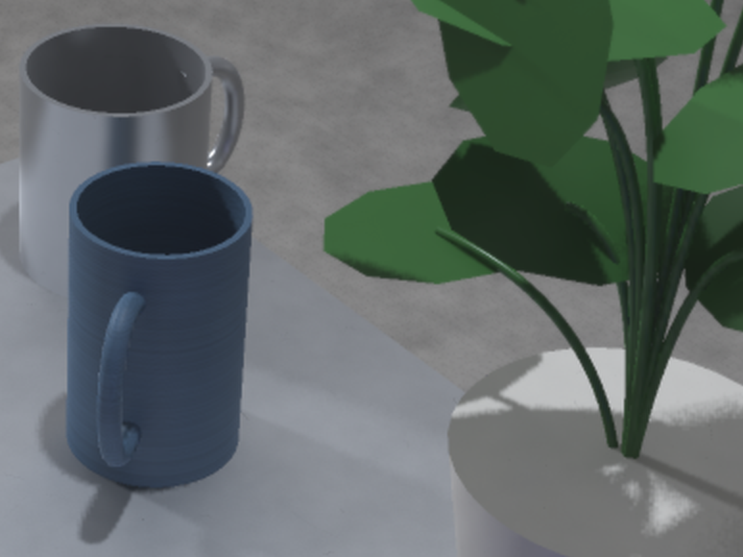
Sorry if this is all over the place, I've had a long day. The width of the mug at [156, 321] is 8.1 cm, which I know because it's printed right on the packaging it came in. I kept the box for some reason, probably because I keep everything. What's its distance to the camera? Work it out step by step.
True size = 8.1 cm, as given
Edges: (69, 322), (245, 326)
Size in the image = sqrt((245 - 69)^2 + (326 - 322)^2) = 176 px
Focal length ≈ 2420 px
Depth = focal length * true size / size in the image = 2420 * 8.1 / 176 = 111.4 cm
